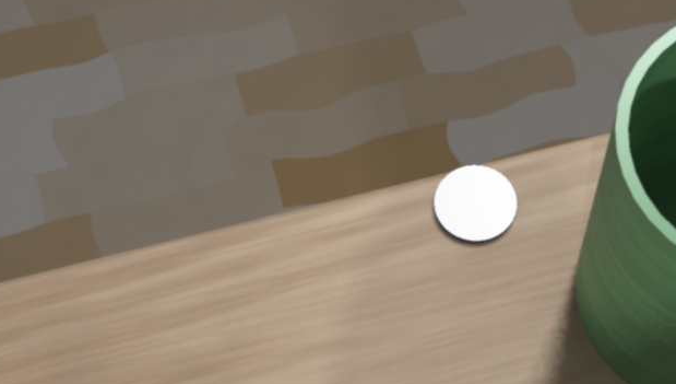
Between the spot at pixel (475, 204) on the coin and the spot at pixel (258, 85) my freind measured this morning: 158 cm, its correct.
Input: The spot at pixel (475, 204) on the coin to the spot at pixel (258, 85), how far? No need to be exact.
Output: 158 cm
